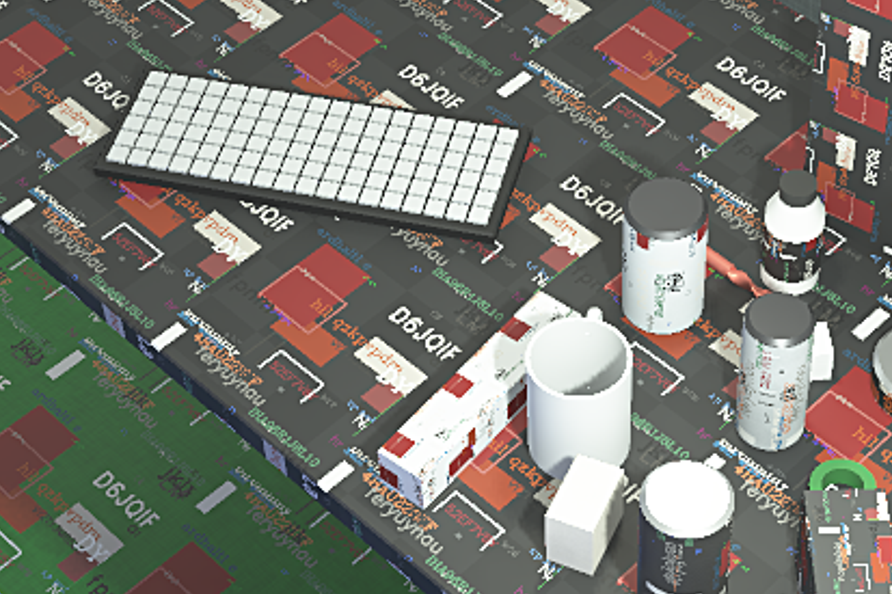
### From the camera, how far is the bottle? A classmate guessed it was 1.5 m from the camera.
1.78 m

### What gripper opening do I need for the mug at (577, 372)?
0.07 m

